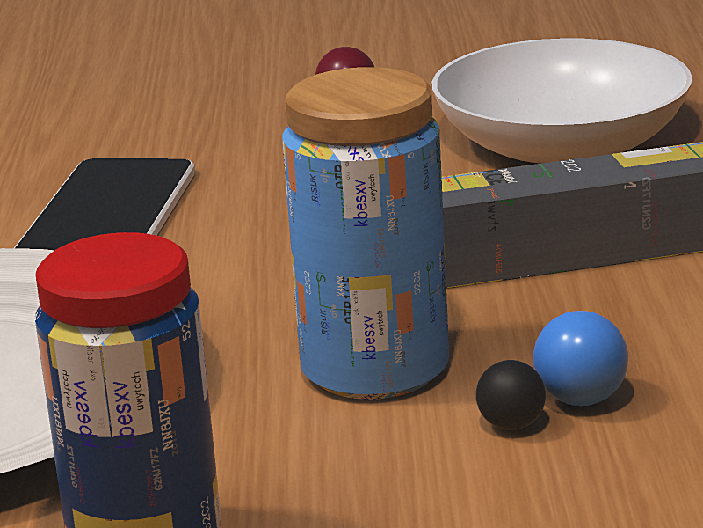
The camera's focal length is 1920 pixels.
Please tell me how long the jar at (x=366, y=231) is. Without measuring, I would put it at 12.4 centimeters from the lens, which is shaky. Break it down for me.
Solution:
Distance ≈ 88.1 cm
Endpoints: (355, 68), (381, 398)
Apparent size = √((381 − 355)² + (398 − 68)²) = 331 px
Physical size = distance × apparent size / focal length = 88.1 × 331 / 1920 = 15.2 cm
